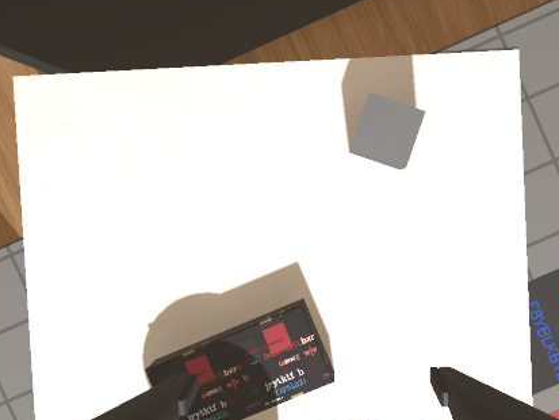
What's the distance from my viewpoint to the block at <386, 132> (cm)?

30.3 cm.

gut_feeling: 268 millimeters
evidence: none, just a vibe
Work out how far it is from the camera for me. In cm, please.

30.3 cm.

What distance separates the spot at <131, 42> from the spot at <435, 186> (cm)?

68.1 cm.

